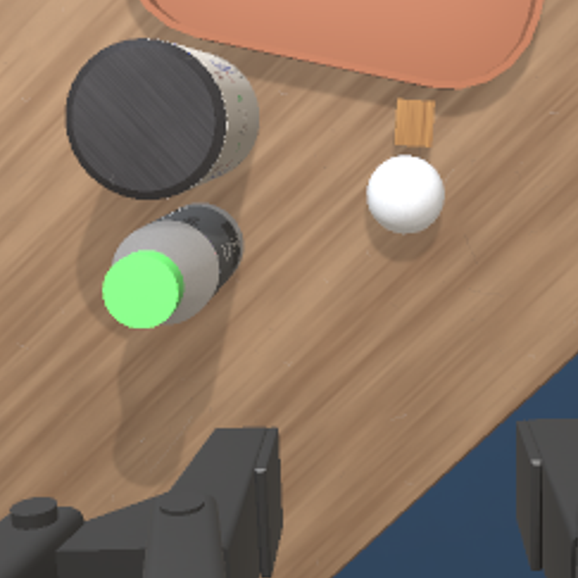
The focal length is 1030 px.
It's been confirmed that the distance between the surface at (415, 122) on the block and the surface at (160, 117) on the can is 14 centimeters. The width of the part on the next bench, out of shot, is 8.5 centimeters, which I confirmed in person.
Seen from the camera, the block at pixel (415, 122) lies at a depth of 49.3 centimeters.
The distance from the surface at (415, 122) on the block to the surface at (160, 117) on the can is 14 centimeters.
